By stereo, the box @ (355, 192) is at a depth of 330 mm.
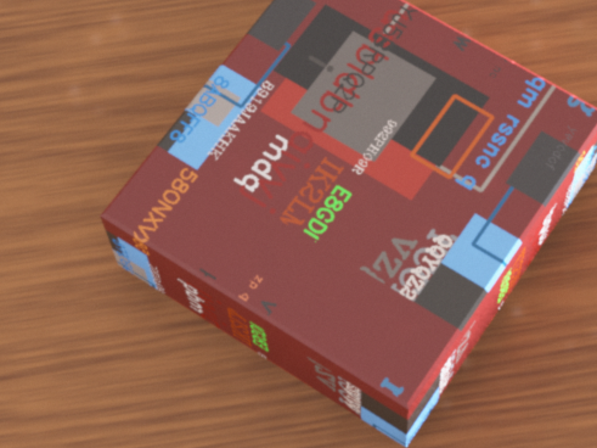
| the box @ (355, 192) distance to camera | 330 mm. |
